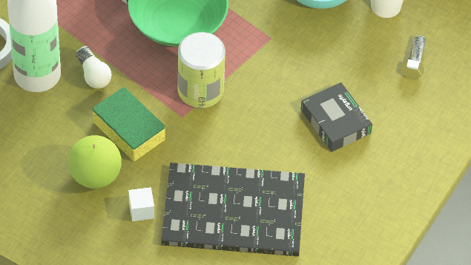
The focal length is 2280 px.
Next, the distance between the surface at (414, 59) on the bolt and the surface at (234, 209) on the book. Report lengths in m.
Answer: 0.41m.
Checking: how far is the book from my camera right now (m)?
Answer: 3.5m.
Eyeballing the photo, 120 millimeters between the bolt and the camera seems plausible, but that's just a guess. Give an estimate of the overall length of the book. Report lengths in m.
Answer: 0.21m.
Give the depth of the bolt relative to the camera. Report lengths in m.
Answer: 3.65m.
